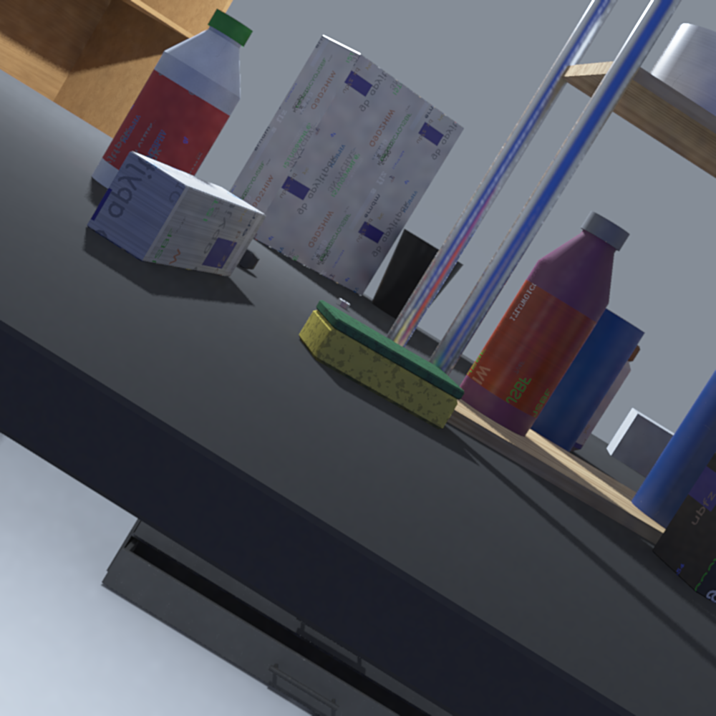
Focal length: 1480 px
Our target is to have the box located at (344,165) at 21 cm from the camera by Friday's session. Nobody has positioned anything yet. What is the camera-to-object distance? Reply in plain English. The depth is 142 cm.
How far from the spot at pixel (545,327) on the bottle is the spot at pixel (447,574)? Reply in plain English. Around 49 cm, point to point.
